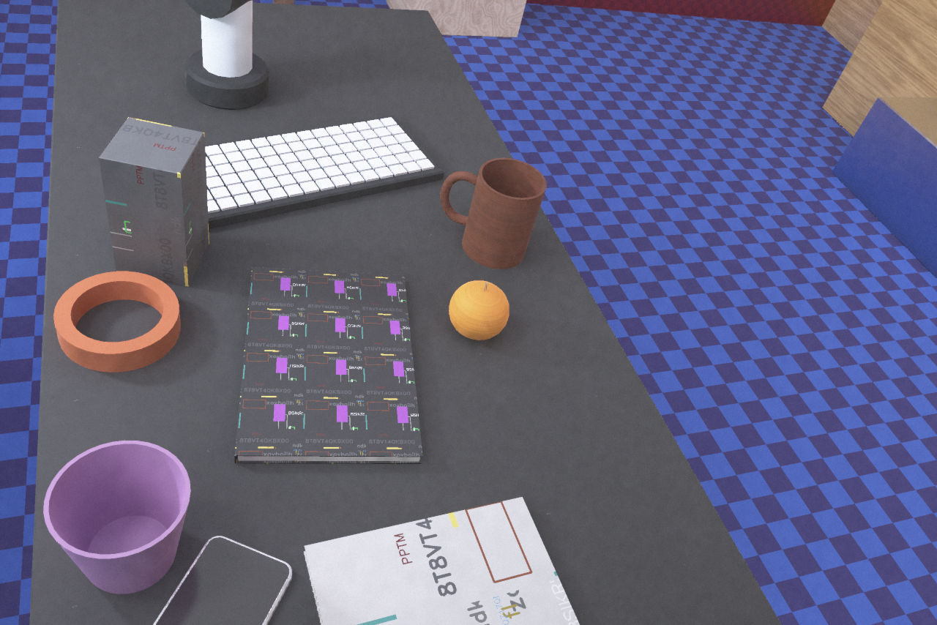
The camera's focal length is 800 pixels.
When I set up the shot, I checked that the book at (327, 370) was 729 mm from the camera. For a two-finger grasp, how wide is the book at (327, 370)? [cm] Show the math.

Distance = 72.9 cm (from the question)
Edges: (243, 365), (413, 366)
Size in the image = √((413 − 243)² + (366 − 365)²) = 170 px
Real size = distance × size in the image / focal length = 72.9 × 170 / 800 = 15.5 cm
